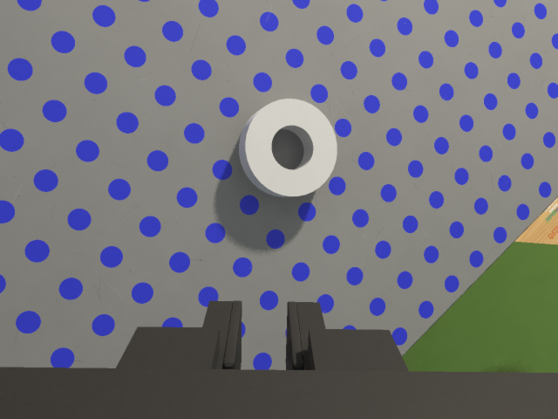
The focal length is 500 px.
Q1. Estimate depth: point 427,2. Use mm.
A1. 420 mm.

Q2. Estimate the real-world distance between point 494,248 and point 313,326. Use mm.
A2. 379 mm.

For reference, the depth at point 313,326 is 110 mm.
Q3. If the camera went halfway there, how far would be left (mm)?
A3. 55 mm.

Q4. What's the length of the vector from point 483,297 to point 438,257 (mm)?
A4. 626 mm.

